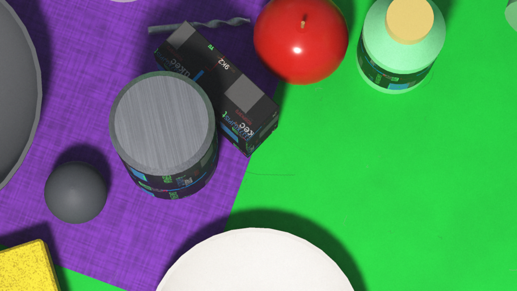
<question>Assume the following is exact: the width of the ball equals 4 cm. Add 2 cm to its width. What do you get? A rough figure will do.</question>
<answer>6 cm</answer>
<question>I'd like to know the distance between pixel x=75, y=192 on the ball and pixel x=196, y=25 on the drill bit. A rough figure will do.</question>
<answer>14 cm</answer>
